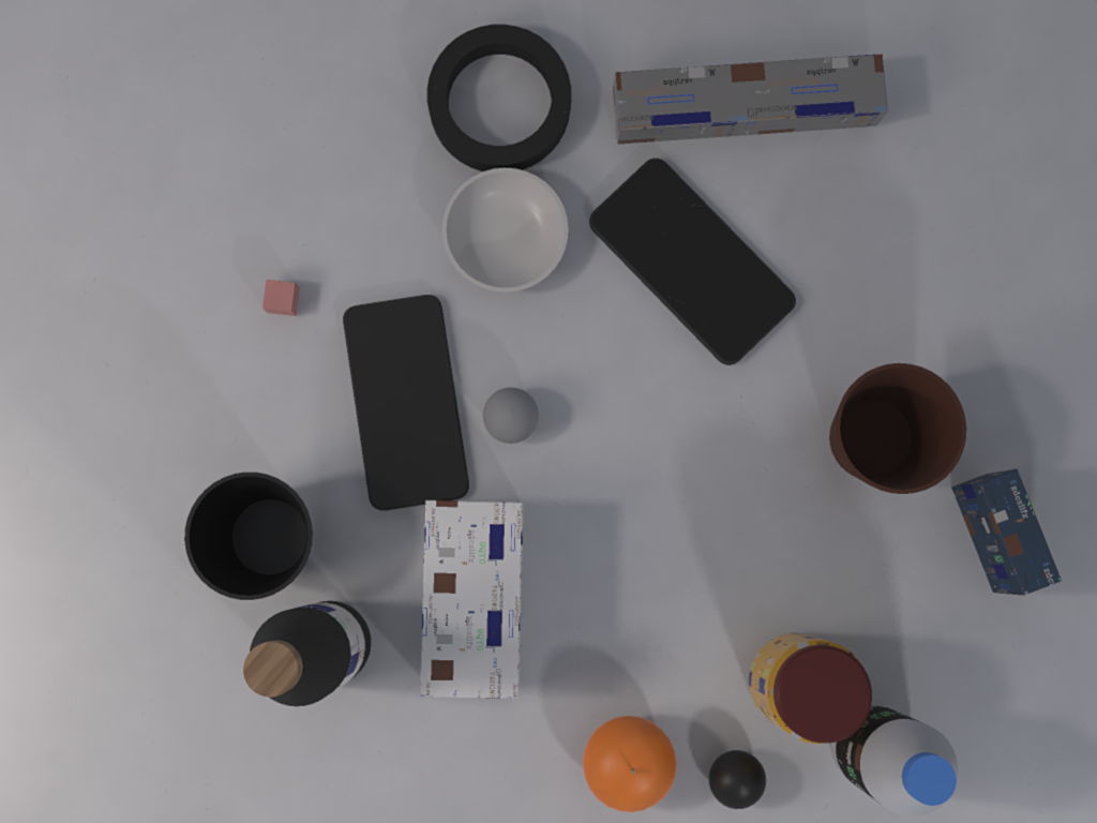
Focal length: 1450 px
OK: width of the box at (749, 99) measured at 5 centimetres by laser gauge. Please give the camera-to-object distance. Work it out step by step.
Actual size = 5.0 cm (your figure)
Edges: (747, 63), (752, 134)
Size in pixels = sqrt((752 - 747)^2 + (134 - 63)^2) = 71 px
Depth = focal length * actual size / size in pixels = 1450 * 5.0 / 71 = 102.1 cm
